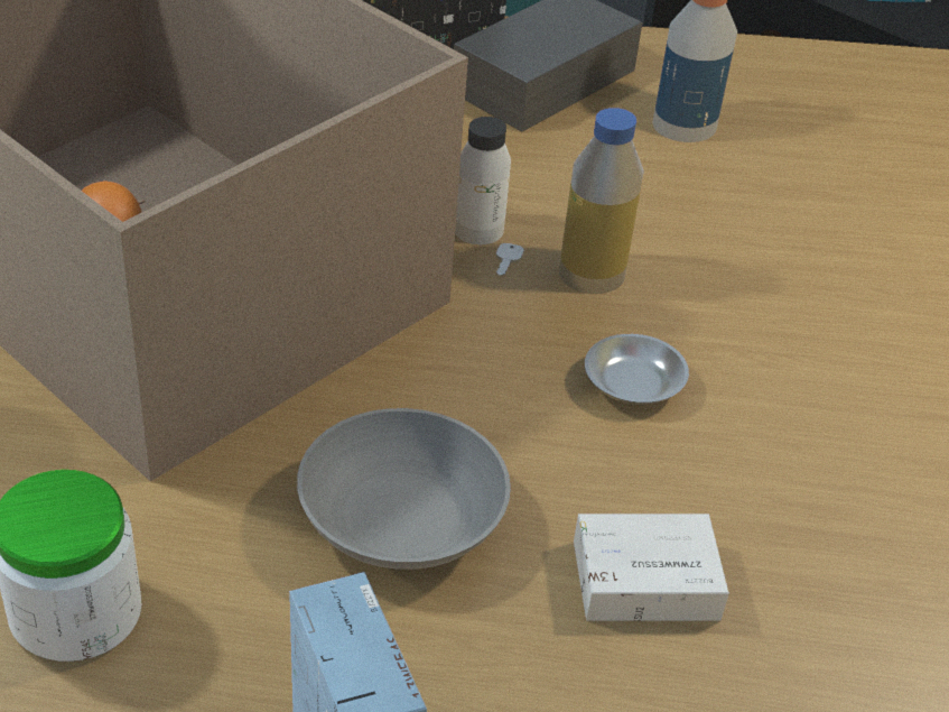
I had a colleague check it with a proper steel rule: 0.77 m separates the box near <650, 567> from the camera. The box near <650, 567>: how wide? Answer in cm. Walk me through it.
Distance from the camera = 77.0 cm (given)
Edges: (578, 568), (722, 567)
Span in the image = sqrt((722 - 578)**2 + (568 - 567)**2) = 144 px
Focal length ~ 1500 px
Real span = distance from the camera * span in the image / focal length = 77.0 * 144 / 1500 = 7.4 cm
